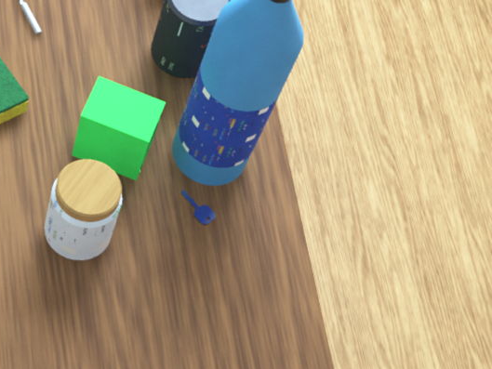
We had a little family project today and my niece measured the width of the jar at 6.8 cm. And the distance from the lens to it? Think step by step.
Actual span = 6.8 cm (given)
Endpoints: (50, 199), (115, 219)
Span in the image = √((115 - 50)² + (219 - 199)²) = 68 px
Focal length ≈ 1200 px
Distance from the camera = focal length × actual span / span in the image = 1200 × 6.8 / 68 = 120.0 cm
